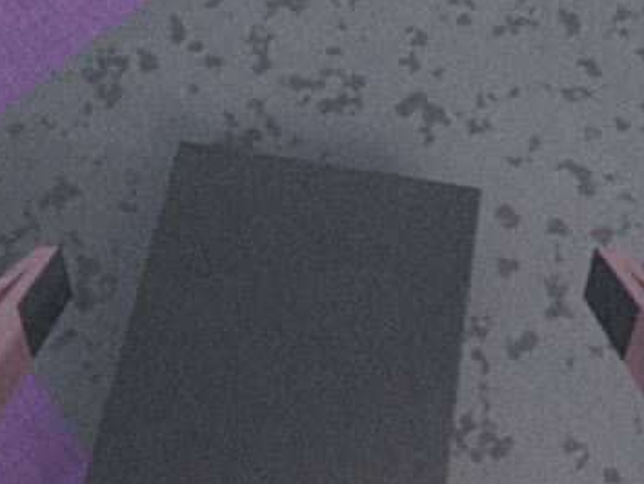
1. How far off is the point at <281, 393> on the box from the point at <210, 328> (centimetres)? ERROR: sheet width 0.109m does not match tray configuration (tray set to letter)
2 cm
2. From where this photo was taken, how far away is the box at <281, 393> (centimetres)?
12.3 cm
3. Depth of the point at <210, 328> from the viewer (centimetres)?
12.7 cm
